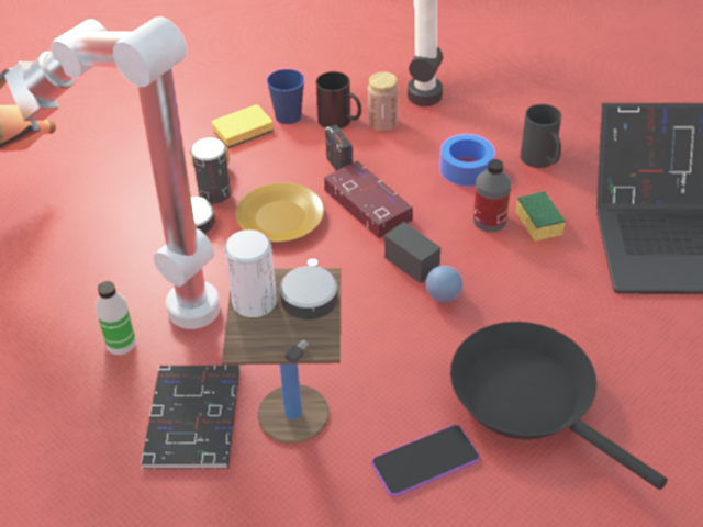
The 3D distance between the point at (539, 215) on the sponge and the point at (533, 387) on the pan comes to 0.4 m.
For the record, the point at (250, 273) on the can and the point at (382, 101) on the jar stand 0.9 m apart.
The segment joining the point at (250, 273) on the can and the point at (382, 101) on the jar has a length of 0.9 m.
